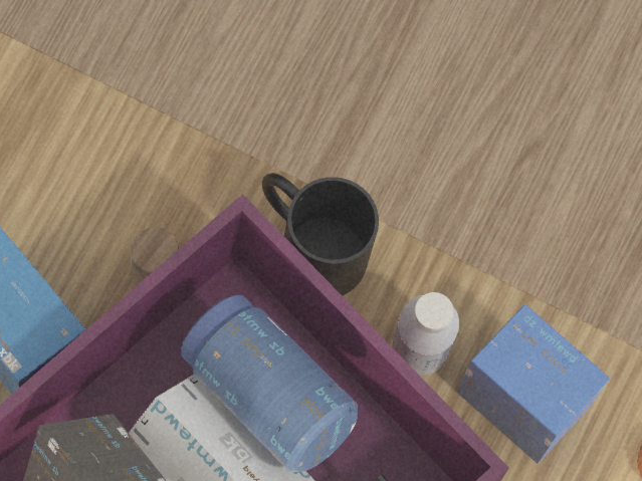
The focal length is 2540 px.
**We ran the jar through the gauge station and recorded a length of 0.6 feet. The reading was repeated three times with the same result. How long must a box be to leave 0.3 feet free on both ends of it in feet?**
That would be 1.2 feet.

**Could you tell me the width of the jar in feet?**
0.3 feet

